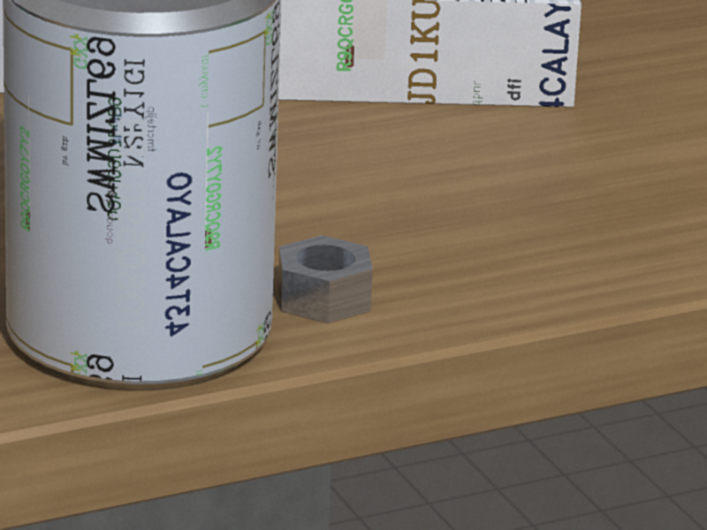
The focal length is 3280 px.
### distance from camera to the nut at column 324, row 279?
92.4 cm

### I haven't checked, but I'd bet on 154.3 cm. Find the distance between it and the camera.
92.4 cm

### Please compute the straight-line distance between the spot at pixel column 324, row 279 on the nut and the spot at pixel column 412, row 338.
3 cm

